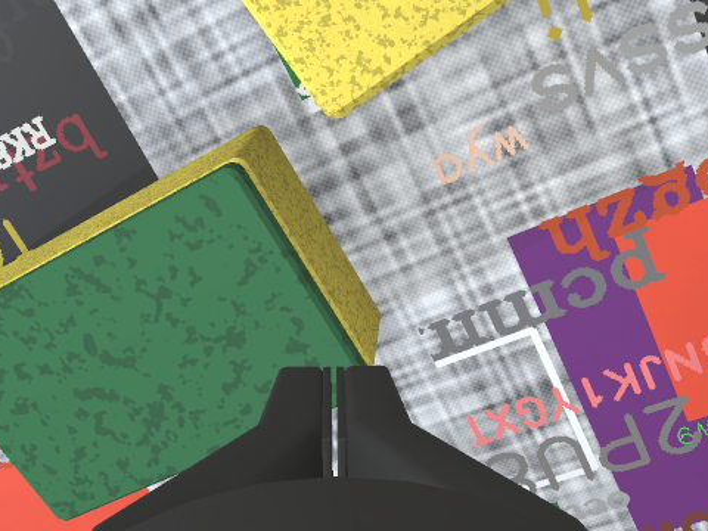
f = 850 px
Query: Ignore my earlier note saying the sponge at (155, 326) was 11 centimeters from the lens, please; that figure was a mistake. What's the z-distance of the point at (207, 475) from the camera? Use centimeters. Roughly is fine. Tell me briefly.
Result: The camera is separated from the point at (207, 475) by 10 centimeters.
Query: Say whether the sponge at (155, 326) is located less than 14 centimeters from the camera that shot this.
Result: Nope.
